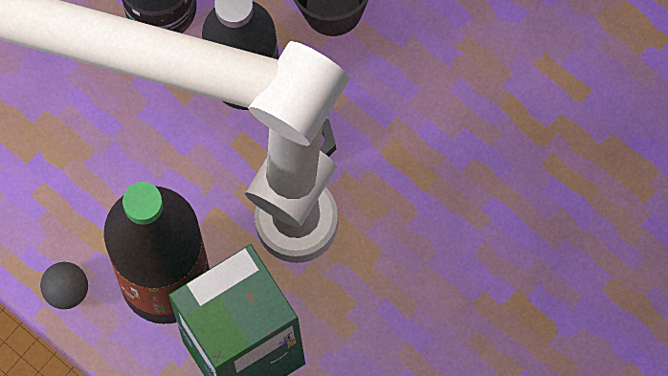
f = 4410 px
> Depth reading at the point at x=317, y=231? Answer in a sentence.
The point at x=317, y=231 has a depth from the camera of 12 feet.
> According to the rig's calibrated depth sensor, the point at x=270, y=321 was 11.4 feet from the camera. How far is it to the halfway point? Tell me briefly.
That comes to 5.7 feet.
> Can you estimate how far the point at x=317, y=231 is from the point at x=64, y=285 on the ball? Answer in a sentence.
The segment joining the point at x=64, y=285 on the ball and the point at x=317, y=231 has a length of 0.7 feet.
